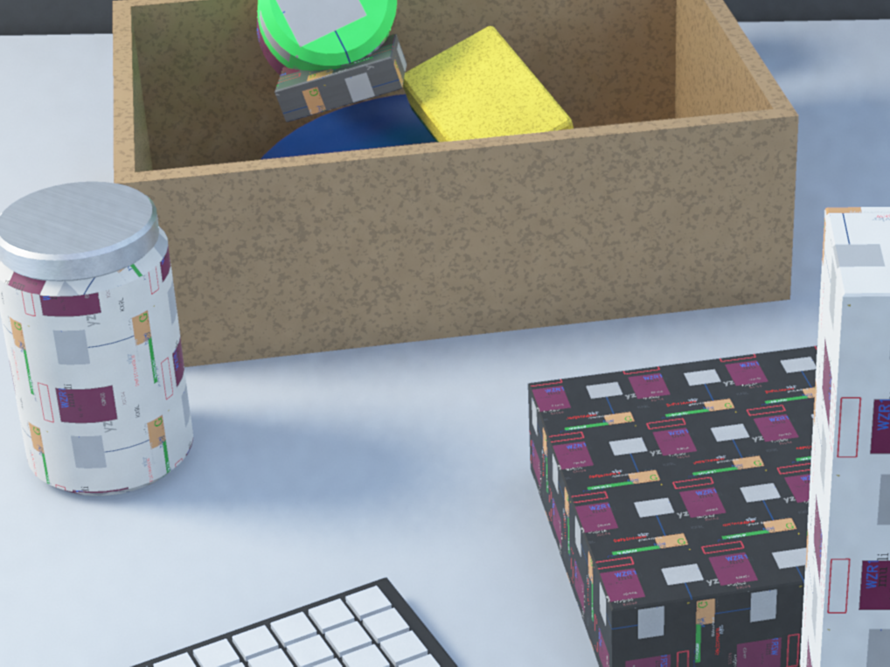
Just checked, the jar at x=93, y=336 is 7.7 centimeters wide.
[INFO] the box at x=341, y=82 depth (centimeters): 112.7
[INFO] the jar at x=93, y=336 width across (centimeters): 7.7
